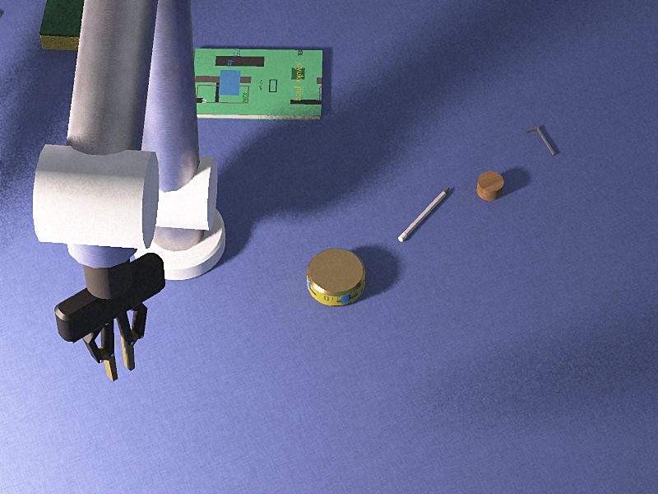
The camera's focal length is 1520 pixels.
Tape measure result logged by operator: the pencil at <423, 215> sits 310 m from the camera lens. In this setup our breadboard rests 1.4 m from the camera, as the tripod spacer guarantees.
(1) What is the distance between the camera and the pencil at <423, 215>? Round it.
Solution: It looks closer to 2.3 m, so I'd double-check that 310 m.
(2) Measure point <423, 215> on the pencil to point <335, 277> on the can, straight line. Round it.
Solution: Looks like 0.2 m.
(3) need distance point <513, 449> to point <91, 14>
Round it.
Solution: Roughly 0.8 m in a straight line.
